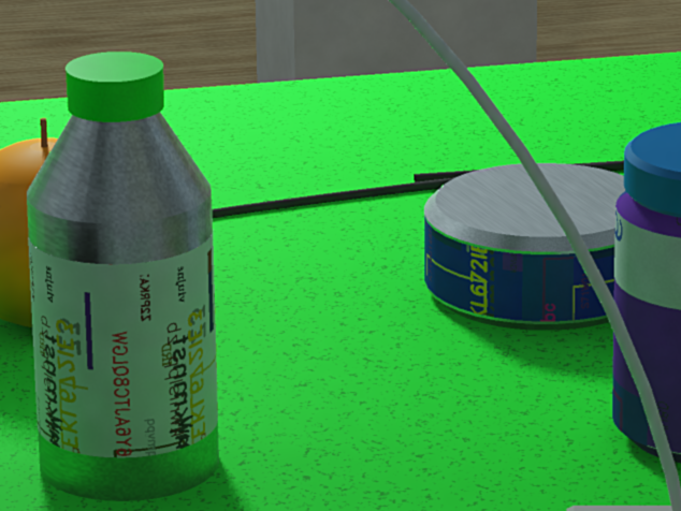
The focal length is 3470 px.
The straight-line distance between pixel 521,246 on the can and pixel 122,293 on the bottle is 7.5 inches.
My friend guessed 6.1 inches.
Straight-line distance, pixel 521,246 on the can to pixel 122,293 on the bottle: 7.5 inches.
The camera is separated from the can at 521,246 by 47.3 inches.
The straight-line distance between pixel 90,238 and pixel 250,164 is 12.9 inches.
